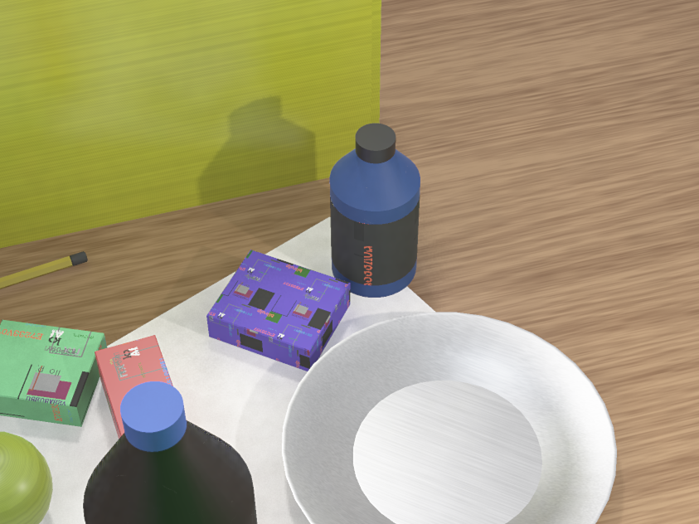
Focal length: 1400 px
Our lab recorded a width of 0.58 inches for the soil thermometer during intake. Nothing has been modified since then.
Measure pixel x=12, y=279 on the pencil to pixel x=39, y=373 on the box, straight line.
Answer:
4.6 inches
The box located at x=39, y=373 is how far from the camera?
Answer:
40.8 inches
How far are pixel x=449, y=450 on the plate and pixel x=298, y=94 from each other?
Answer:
12.5 inches
